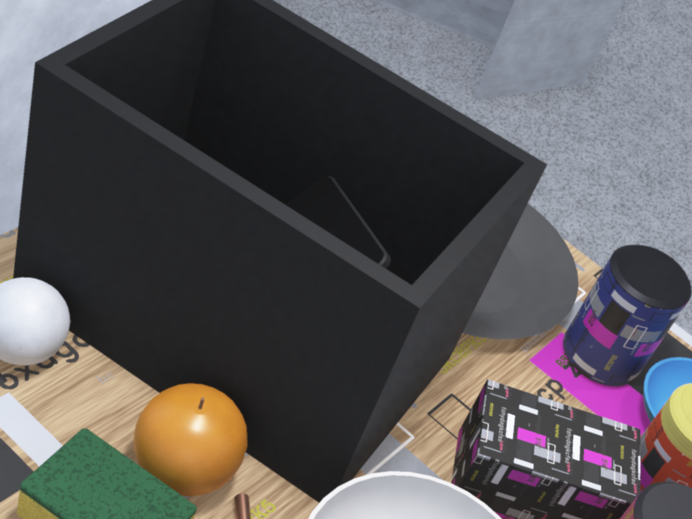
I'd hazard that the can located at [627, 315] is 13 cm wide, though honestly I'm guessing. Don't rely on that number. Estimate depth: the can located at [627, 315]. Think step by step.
True size ≈ 7.2 cm
Edge pixels: (590, 291), (662, 339)
Size in the image = √((662 - 590)² + (339 - 291)²) = 87 px
Focal length ≈ 1170 px
Depth = focal length · true size / size in the image = 1170 · 7.2 / 87 = 96.8 cm
